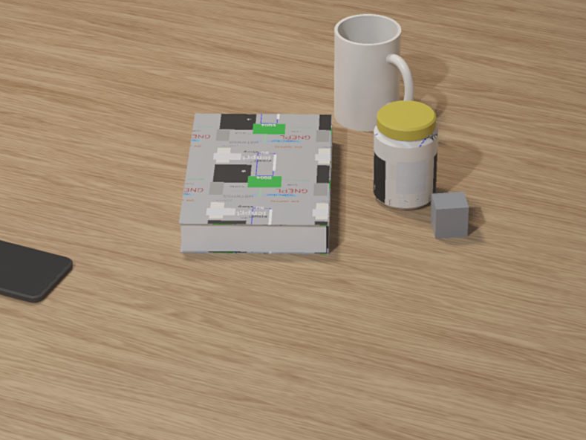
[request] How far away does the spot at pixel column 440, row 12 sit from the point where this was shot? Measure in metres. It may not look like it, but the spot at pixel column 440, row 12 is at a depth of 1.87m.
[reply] 1.87m.
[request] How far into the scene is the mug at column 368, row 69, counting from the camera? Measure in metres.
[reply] 1.66m.
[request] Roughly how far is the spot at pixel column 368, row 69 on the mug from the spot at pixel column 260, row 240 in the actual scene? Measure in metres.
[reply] 0.21m.
